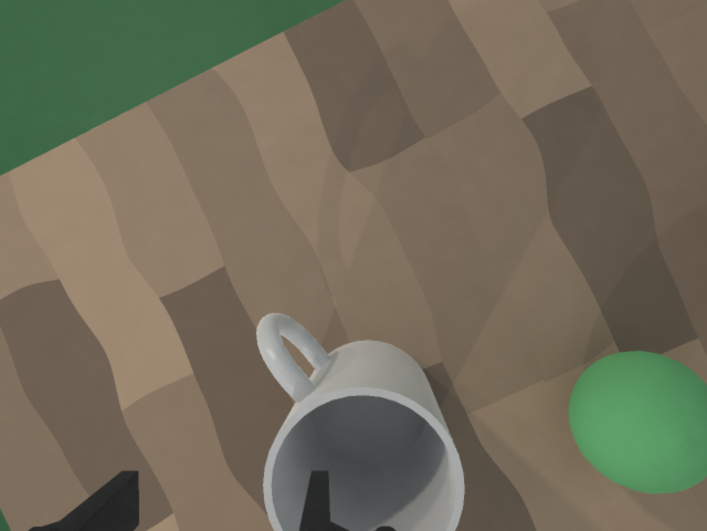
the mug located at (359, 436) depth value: 279 millimeters
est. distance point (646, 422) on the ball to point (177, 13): 1096 millimeters
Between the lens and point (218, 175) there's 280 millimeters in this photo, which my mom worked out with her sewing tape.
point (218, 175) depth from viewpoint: 280 millimeters
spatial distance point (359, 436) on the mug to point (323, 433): 20 millimeters
